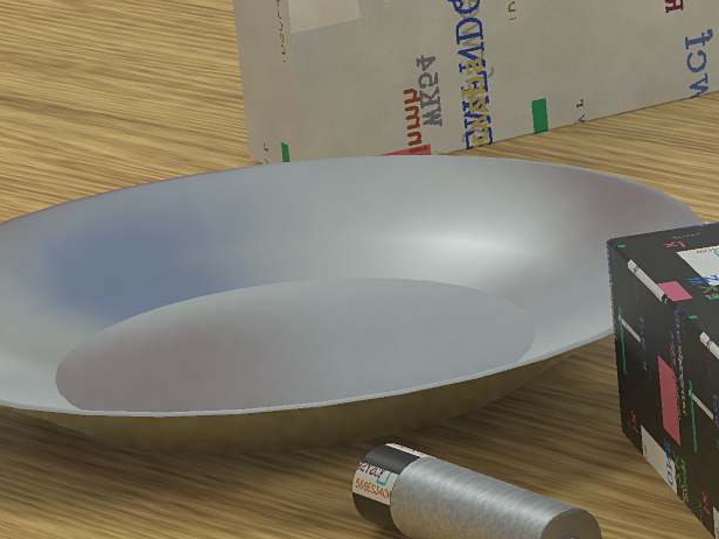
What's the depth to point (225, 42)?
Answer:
139.2 centimetres
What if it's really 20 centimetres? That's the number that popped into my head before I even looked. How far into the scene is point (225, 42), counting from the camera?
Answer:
139.2 centimetres
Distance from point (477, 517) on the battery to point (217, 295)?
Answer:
22 centimetres
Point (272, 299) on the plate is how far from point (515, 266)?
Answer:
6.3 centimetres
